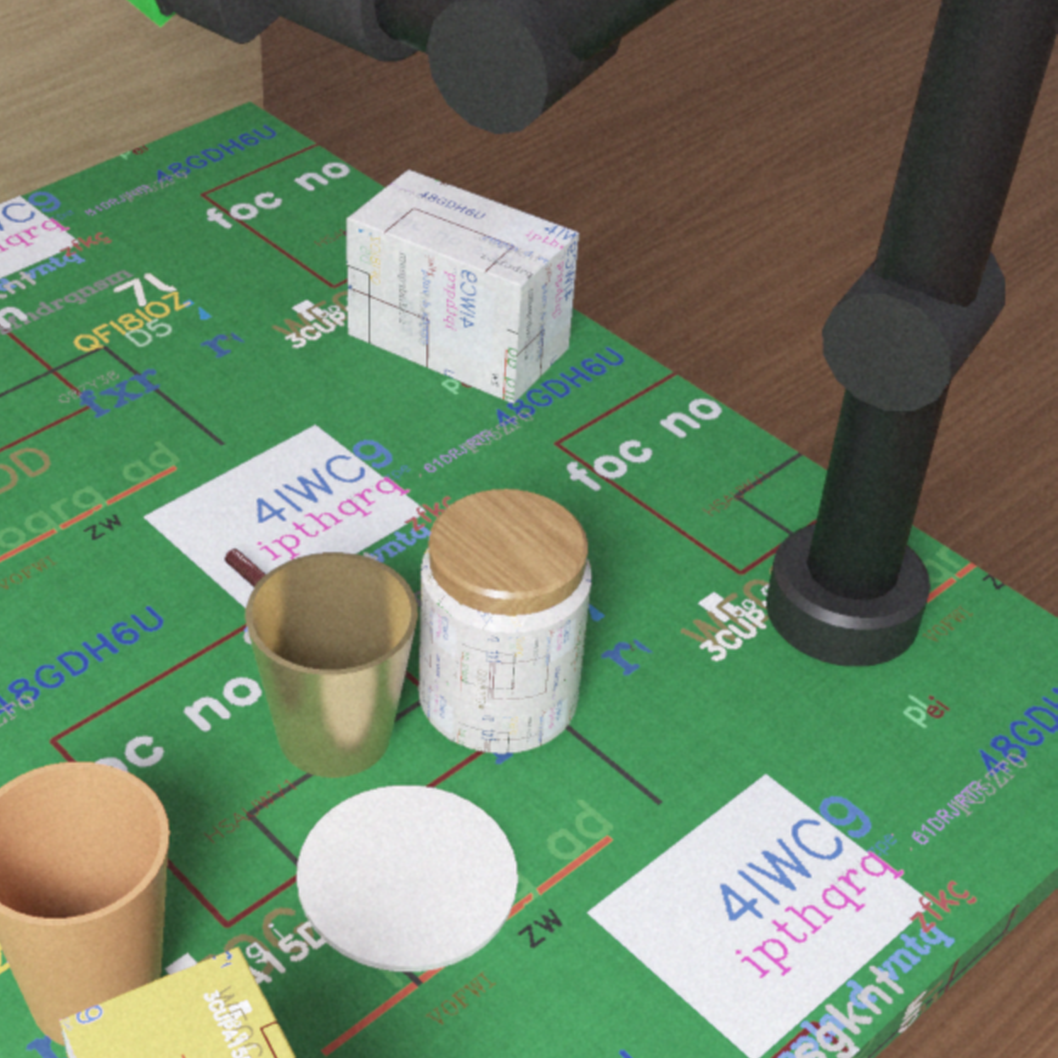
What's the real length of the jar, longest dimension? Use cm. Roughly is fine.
approx. 12 centimetres
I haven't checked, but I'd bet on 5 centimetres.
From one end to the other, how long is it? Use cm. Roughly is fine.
approx. 12 centimetres
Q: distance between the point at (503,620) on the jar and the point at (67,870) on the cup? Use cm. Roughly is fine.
approx. 22 centimetres
